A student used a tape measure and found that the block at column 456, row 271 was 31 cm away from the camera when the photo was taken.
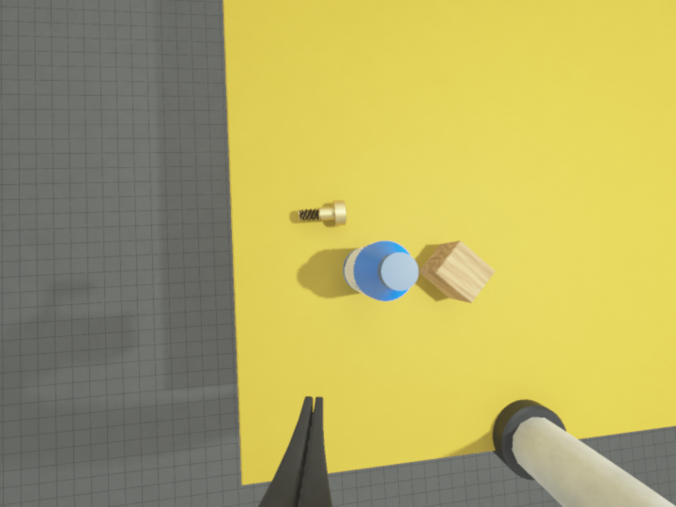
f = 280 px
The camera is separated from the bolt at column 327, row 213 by 32.5 cm.
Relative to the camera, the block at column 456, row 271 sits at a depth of 31 cm.
